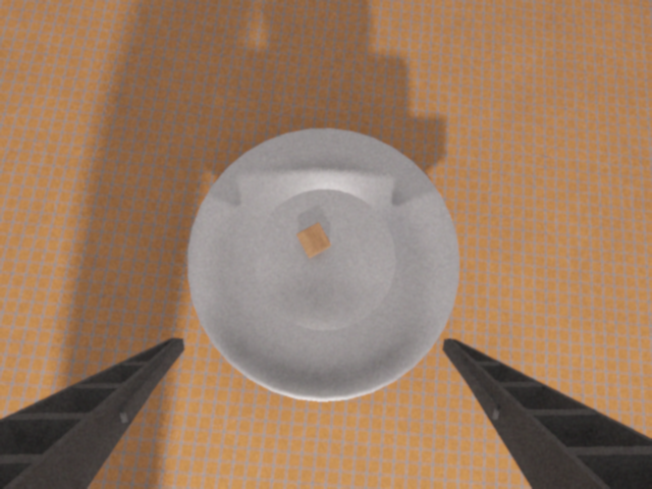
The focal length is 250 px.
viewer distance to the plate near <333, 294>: 184 millimetres
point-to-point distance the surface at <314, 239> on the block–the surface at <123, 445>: 195 millimetres
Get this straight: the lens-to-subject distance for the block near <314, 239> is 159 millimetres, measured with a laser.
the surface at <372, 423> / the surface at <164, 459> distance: 138 millimetres
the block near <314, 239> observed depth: 159 millimetres
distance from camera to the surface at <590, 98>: 203 millimetres
